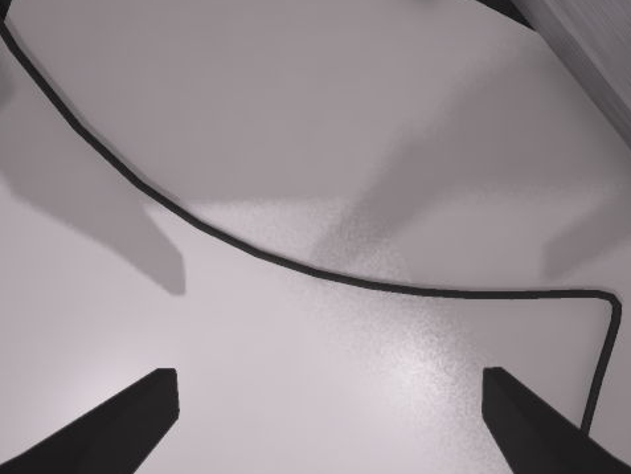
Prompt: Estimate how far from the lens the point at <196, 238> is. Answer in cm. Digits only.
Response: 17.3

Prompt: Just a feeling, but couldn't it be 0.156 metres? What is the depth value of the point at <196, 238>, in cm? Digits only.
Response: 17.3

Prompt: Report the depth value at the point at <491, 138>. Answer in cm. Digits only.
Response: 15.6

